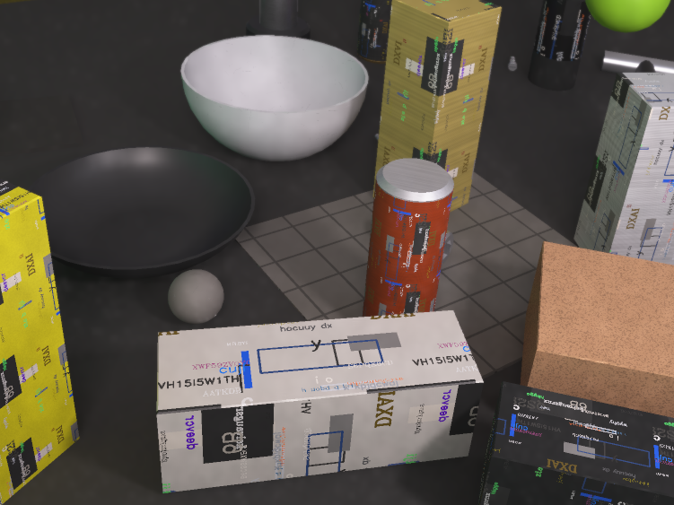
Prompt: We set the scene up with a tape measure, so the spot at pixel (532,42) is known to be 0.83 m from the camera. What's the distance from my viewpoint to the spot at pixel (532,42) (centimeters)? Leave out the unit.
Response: 83

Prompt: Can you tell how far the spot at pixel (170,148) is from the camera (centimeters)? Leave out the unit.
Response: 55.6

